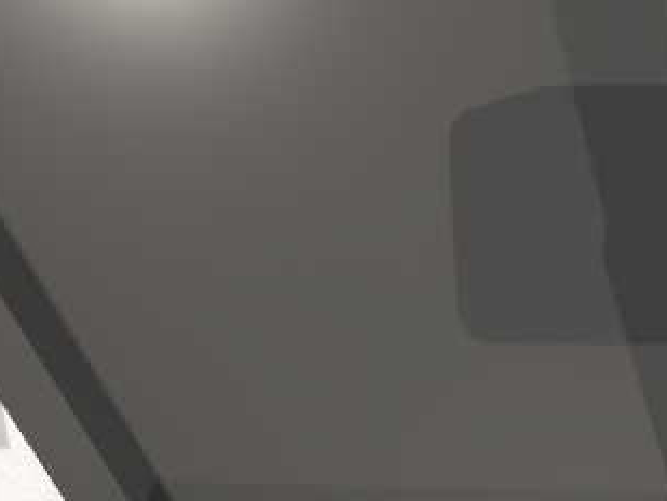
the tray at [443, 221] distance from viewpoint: 10 cm
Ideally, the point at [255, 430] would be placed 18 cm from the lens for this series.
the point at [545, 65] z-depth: 9 cm
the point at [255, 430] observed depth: 10 cm
